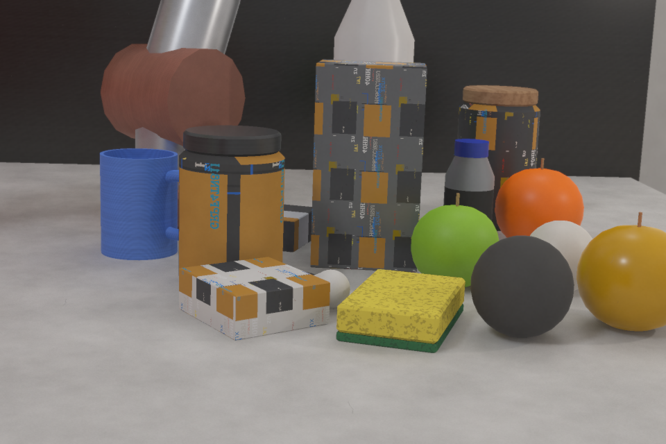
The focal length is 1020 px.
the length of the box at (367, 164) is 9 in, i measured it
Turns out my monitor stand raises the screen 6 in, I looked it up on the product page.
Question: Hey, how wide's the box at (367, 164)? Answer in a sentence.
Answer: The box at (367, 164) has a width of 5 in.

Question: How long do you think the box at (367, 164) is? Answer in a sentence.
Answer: The overall length of the box at (367, 164) works out to 9 in.

